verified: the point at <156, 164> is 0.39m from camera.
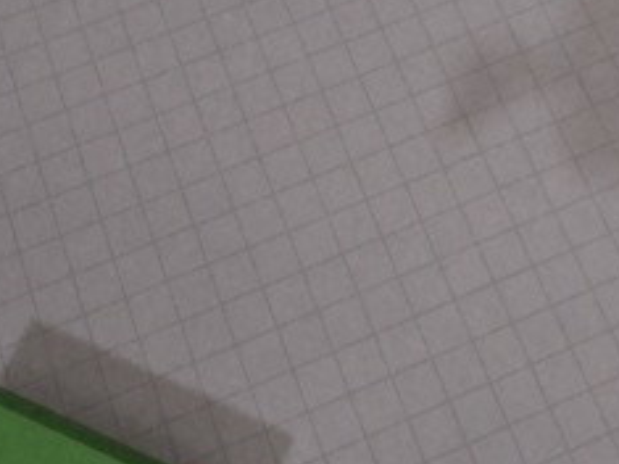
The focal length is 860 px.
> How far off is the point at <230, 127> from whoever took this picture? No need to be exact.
~0.39m.
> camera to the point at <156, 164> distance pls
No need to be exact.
0.39m.
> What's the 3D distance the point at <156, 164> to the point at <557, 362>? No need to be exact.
~0.19m.
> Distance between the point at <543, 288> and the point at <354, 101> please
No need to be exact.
~0.12m.
